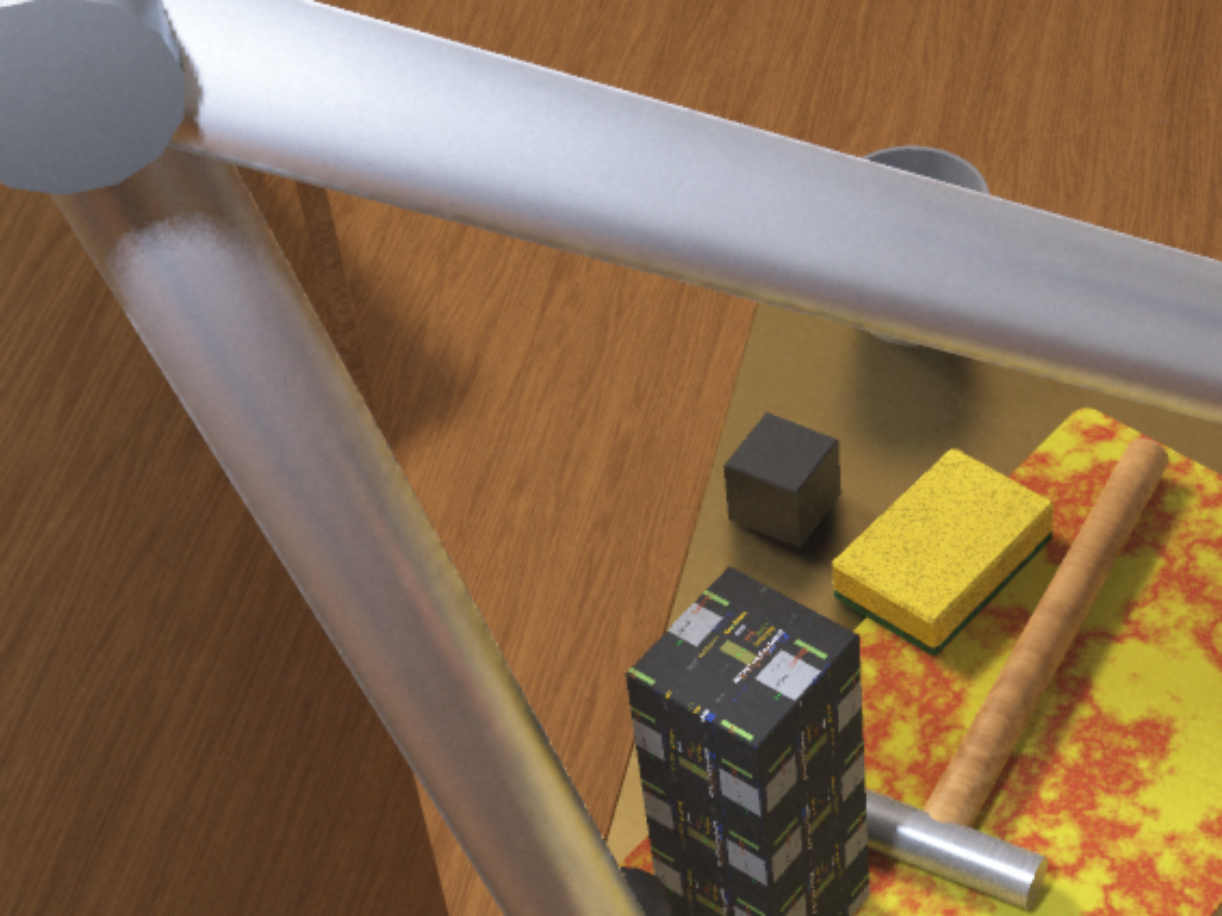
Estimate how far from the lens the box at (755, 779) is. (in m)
1.098

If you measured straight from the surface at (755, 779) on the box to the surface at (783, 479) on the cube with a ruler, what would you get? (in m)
0.324

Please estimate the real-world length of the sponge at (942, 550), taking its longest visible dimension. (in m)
0.11

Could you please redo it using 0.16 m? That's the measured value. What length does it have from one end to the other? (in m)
0.16

